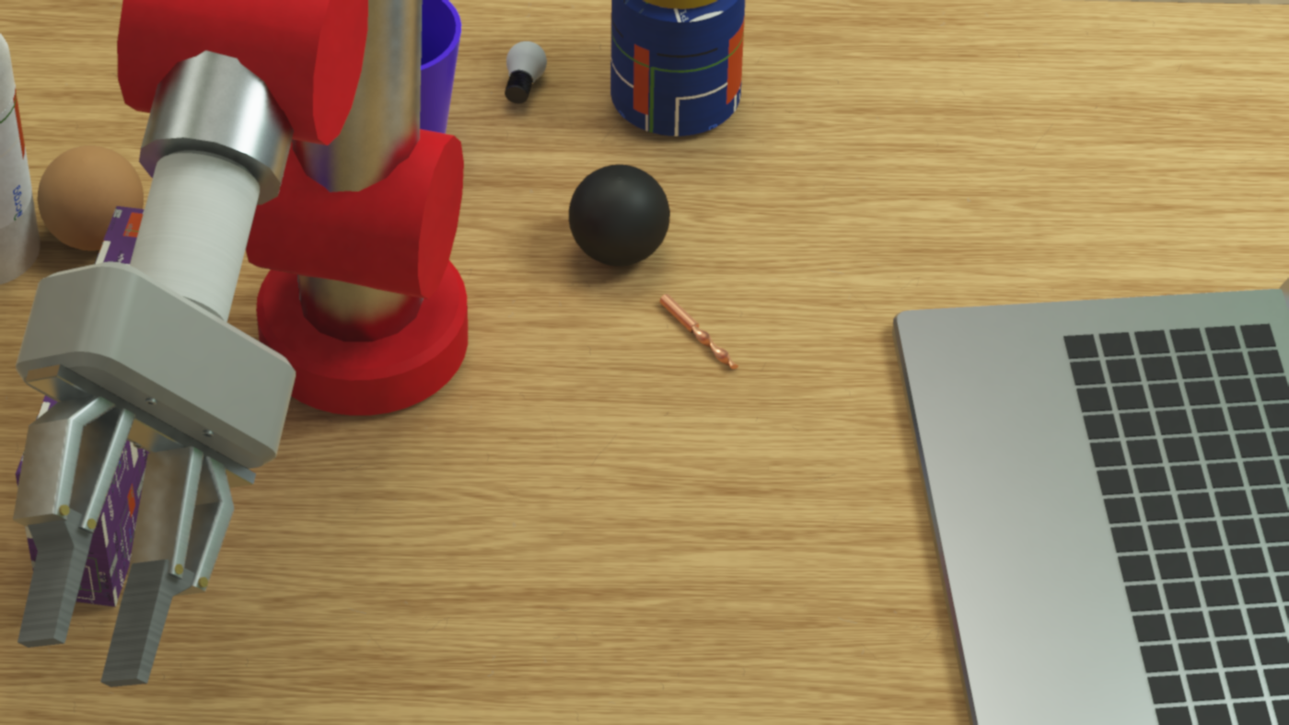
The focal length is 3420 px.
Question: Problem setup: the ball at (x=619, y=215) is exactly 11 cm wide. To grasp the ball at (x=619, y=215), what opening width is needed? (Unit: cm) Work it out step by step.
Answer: Actual size ~ 11.0 cm (as stated)
No estimate is needed, so the answer is 11.0 cm.
